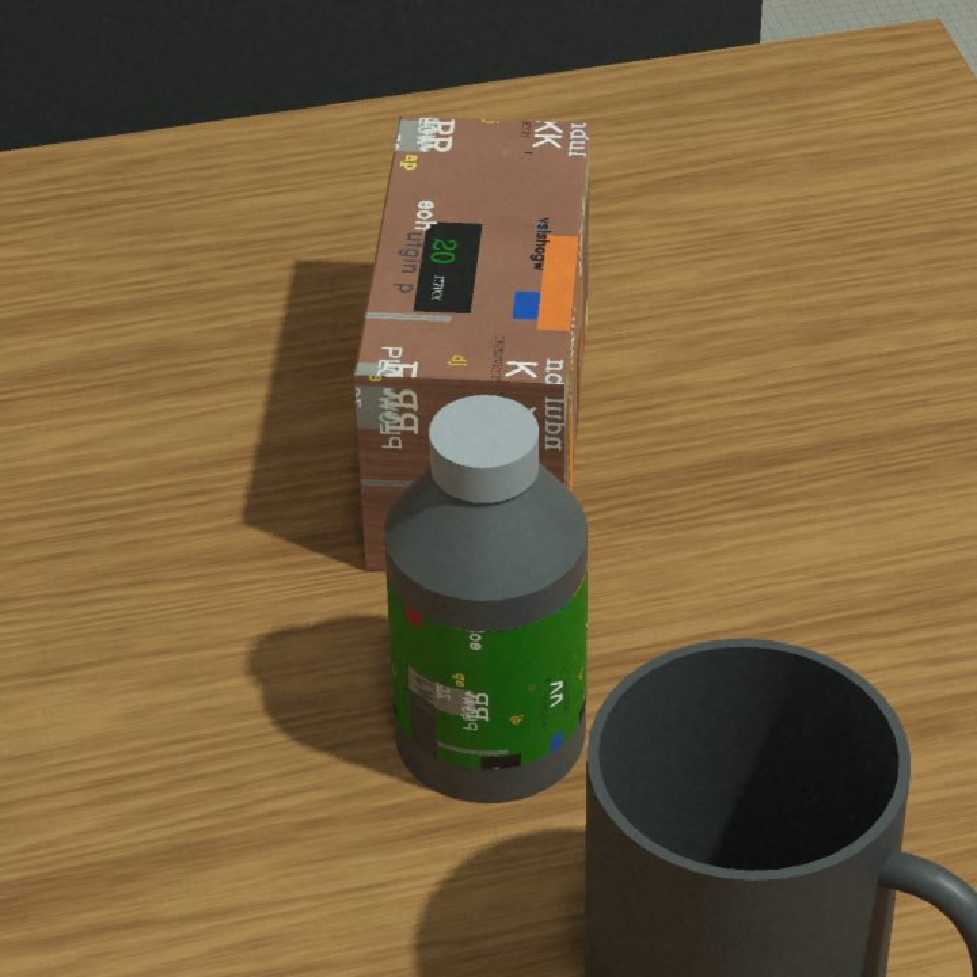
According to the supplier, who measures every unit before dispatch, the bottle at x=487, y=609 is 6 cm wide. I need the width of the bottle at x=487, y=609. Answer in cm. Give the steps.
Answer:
Physical span ≈ 6.0 cm (from the question)
No estimate is needed, so the answer is 6.0 cm.
